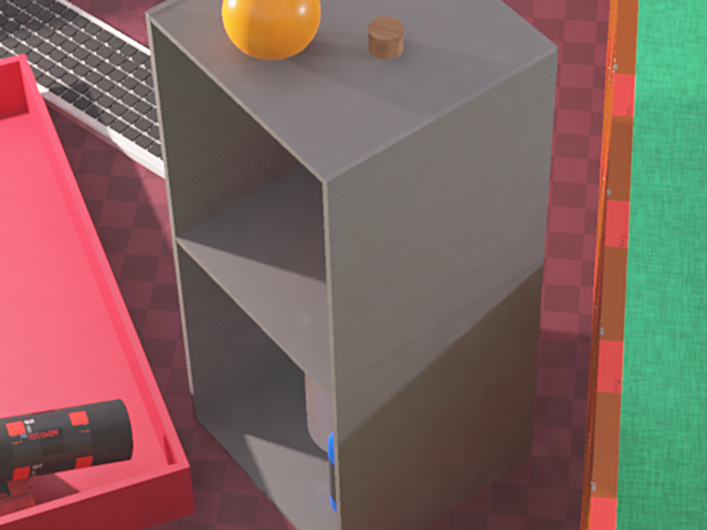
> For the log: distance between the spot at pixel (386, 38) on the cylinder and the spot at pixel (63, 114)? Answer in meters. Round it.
0.8 m
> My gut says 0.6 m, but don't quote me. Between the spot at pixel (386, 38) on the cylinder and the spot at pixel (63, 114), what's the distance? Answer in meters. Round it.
0.8 m
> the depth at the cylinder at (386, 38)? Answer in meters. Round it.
1.8 m
